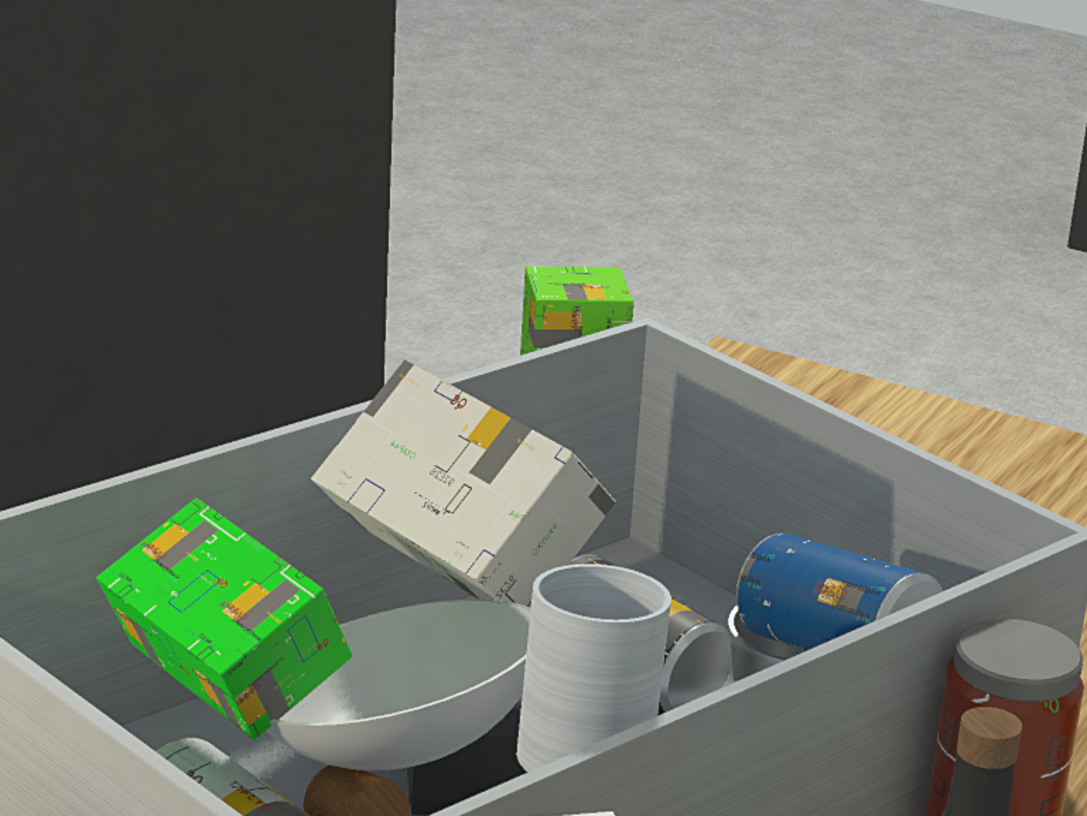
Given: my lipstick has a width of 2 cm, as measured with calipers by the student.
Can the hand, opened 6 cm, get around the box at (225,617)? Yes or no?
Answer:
no
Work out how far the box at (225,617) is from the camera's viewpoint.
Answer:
about 146 cm
